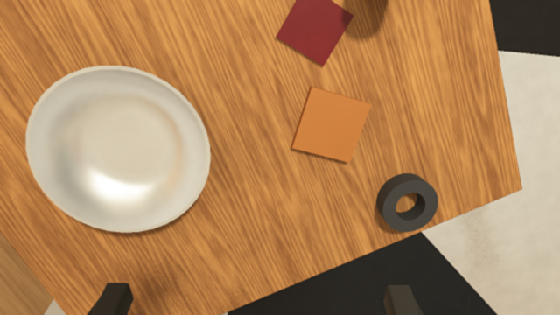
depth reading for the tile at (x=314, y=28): 33.6 centimetres
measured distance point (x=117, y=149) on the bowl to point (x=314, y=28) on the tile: 21 centimetres
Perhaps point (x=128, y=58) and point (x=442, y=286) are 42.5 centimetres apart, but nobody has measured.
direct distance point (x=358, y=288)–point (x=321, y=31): 68.9 centimetres
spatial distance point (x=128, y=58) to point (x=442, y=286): 74.3 centimetres
